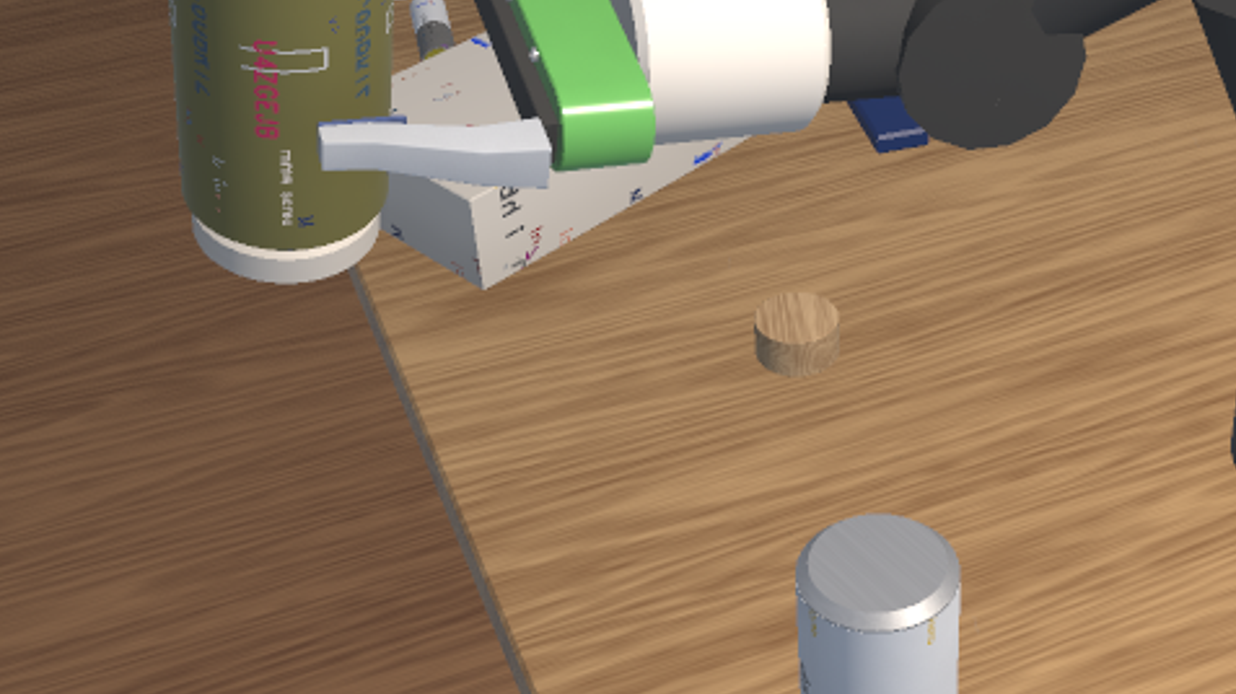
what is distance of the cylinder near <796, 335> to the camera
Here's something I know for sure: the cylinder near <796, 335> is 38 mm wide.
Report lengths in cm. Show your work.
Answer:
Actual span = 3.8 cm, as given
Edges: (755, 334), (838, 334)
Apparent span = 838 - 755 = 83 px
Focal length ≈ 1950 px
Depth = focal length * actual span / apparent span = 1950 * 3.8 / 83 = 89.3 cm
